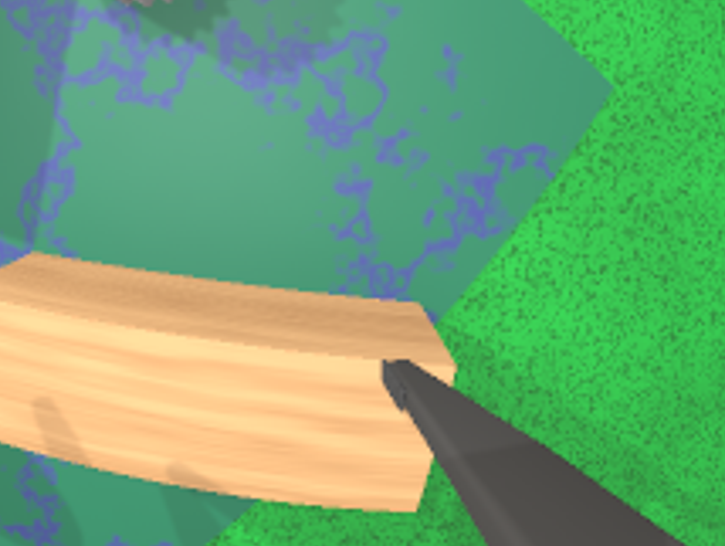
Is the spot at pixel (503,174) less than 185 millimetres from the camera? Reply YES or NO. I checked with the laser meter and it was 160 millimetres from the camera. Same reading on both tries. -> YES
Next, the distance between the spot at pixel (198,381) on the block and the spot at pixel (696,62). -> I get 173 millimetres.
